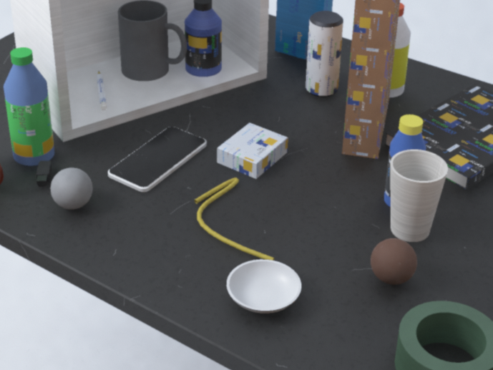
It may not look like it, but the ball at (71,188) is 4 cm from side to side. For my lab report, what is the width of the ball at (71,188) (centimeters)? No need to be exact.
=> 4
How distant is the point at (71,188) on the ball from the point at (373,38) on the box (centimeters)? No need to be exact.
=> 34
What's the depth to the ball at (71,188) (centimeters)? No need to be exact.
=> 95
